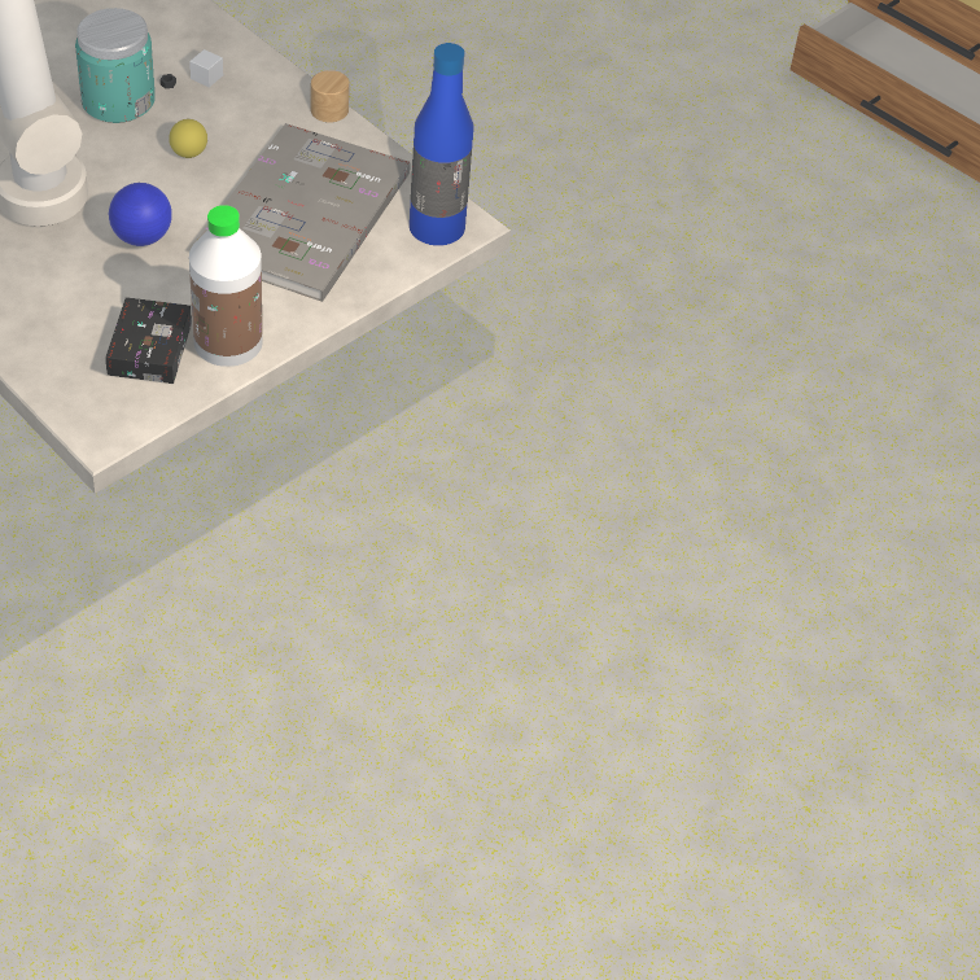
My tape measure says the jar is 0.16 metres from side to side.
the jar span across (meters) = 0.16
